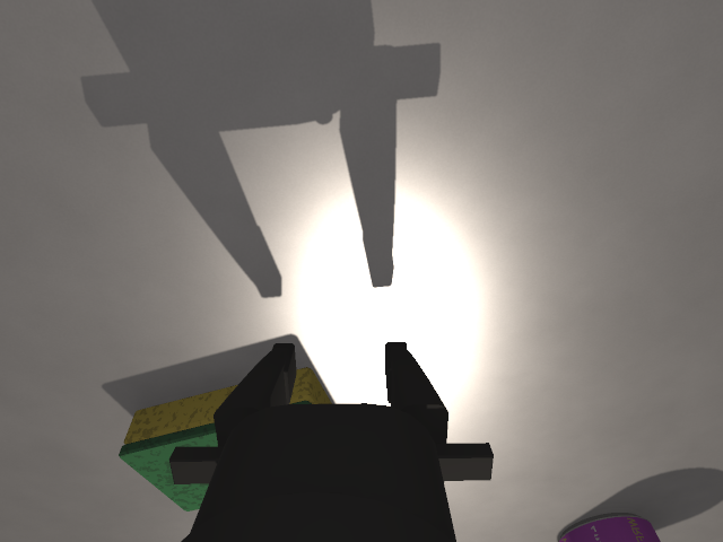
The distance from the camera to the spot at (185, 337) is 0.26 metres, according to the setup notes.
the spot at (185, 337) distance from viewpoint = 0.26 metres
